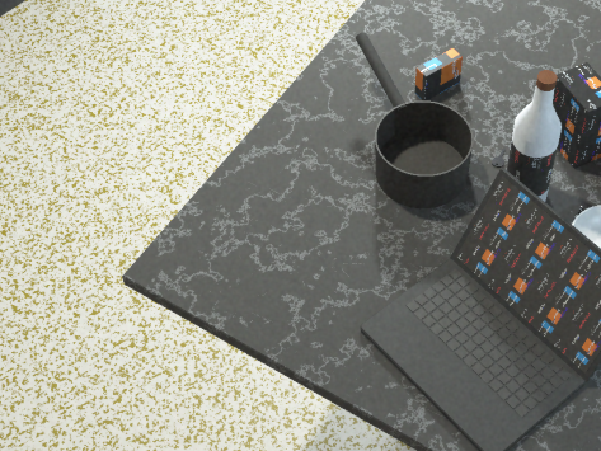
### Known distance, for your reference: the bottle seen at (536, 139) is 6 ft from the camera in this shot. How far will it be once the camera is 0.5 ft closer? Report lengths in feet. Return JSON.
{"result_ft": 5.5}

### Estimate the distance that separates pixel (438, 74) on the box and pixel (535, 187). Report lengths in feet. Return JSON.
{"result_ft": 1}

